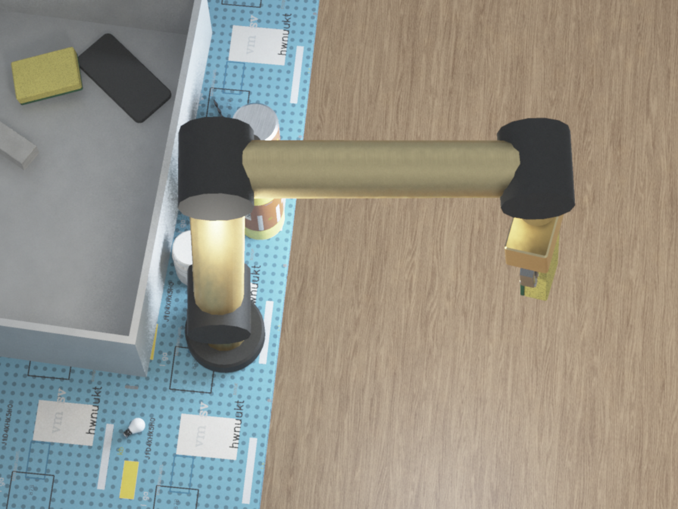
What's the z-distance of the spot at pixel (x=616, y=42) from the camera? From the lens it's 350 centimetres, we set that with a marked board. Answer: 350 centimetres
